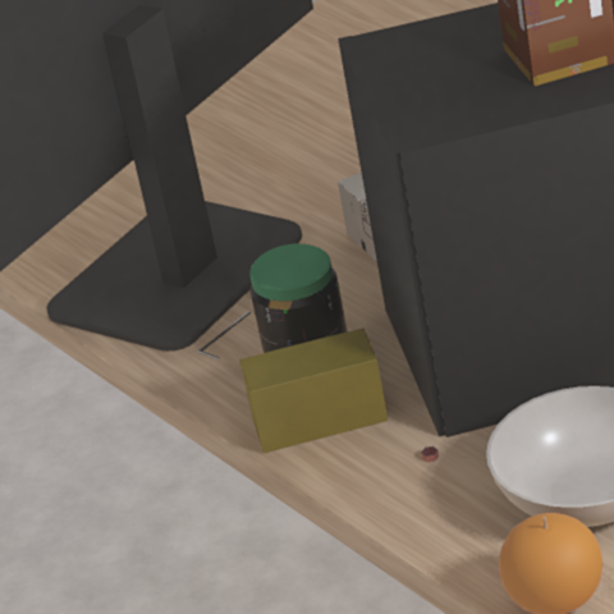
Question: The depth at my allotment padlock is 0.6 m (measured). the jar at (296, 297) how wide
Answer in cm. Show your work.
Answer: Depth ≈ 212.0 cm
Edge pixels: (252, 303), (338, 285)
Span in pixels = √((338 - 252)² + (303 - 285)²) = 88 px
Focal length ≈ 2410 px
Real span = depth × span in pixels / focal length = 212.0 × 88 / 2410 = 7.7 cm
